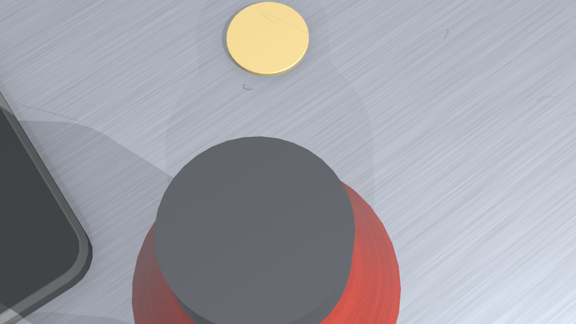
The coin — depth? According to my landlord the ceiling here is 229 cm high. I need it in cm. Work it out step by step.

Physical span ≈ 2.5 cm
Edges: (226, 38), (308, 38)
Apparent span = 308 − 226 = 82 px
Focal length ≈ 890 px
Depth = focal length × physical span / apparent span = 890 × 2.5 / 82 = 27.1 cm
